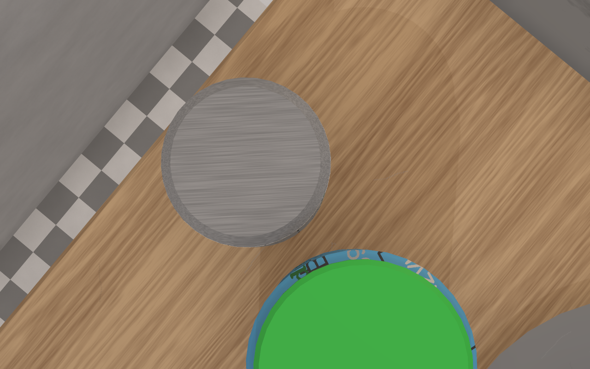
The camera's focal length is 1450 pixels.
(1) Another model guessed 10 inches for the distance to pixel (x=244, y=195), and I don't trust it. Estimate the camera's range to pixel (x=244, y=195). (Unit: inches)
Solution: 22
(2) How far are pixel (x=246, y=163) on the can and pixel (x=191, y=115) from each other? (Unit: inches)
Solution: 1.1
